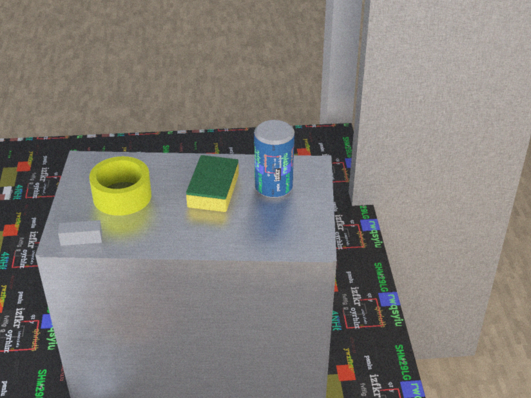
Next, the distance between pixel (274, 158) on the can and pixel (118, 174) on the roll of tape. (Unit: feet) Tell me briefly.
Around 0.9 ft, point to point.

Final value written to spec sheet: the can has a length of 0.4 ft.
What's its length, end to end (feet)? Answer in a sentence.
You said it's 0.4 ft.

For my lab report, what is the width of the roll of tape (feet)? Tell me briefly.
0.3 ft wide.

